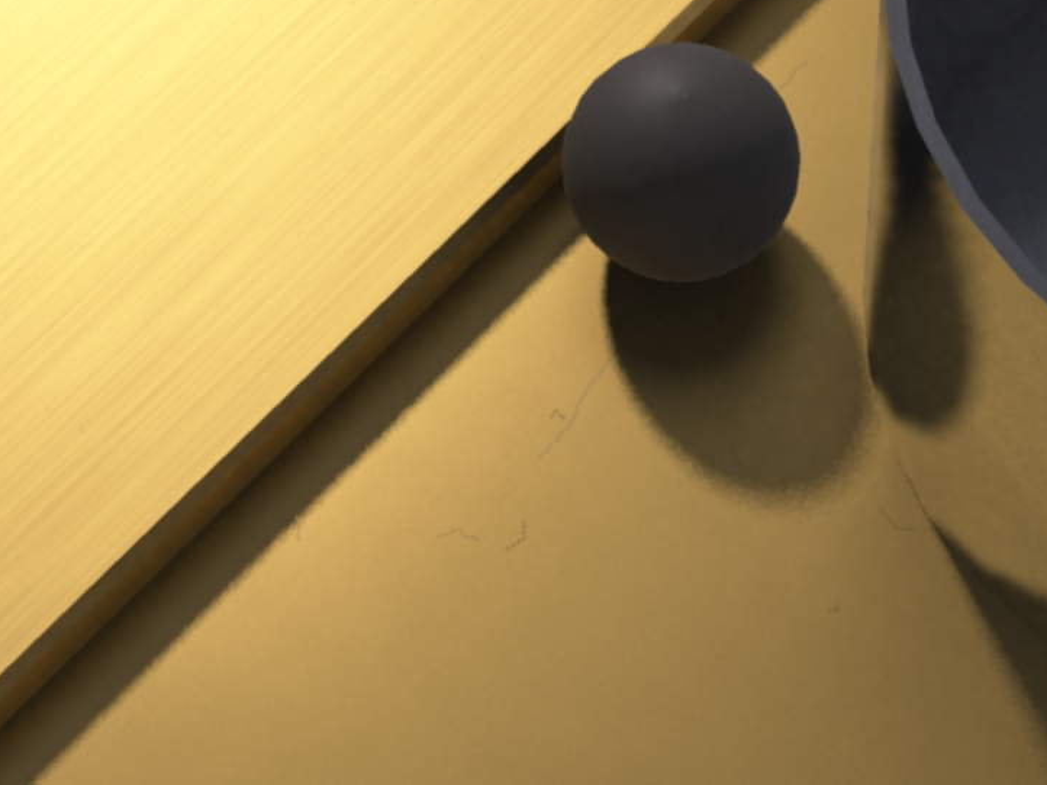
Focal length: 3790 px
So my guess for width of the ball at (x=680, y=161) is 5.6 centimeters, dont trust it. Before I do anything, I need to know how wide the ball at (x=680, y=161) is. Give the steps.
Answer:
Depth ≈ 62.3 cm
Opposite edges: (575, 109), (786, 215)
Size in the image = √((786 - 575)² + (215 - 109)²) = 236 px
Actual size = depth · size in the image / focal length = 62.3 · 236 / 3790 = 3.9 cm
